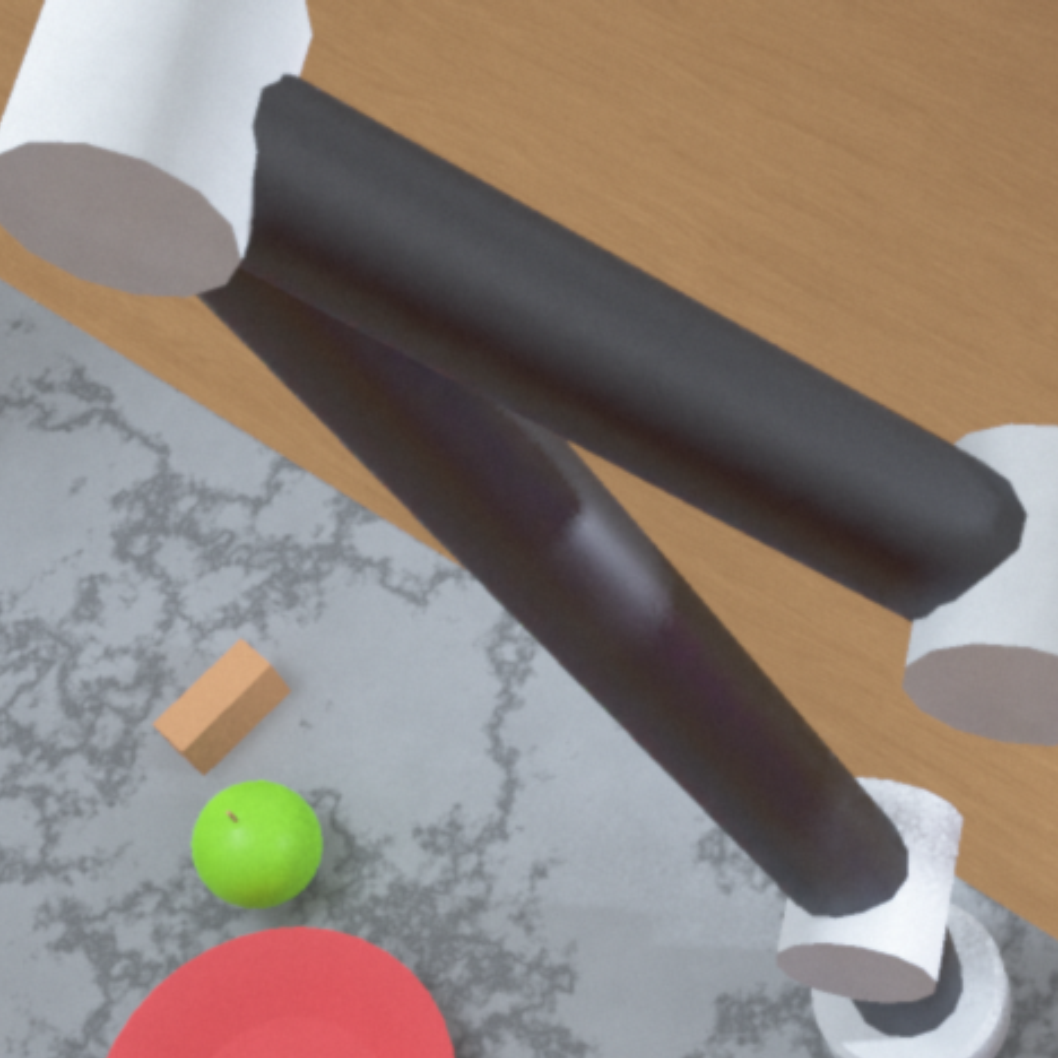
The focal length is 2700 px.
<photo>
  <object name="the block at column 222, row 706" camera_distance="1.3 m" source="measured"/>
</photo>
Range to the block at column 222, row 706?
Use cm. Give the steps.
Depth ≈ 130.0 cm (as stated)
Answer: 130.0 cm
